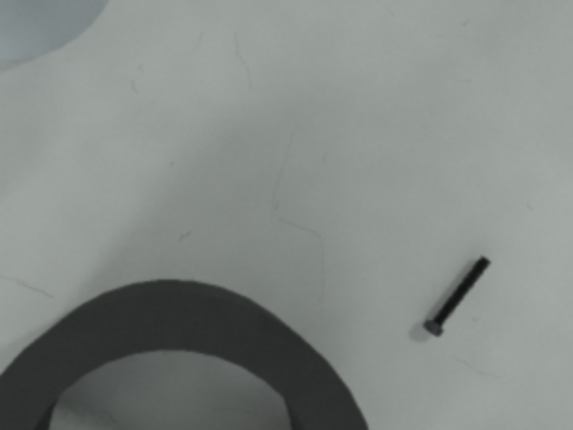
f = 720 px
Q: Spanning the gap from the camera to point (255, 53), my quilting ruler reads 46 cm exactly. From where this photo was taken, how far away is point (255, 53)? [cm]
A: 46
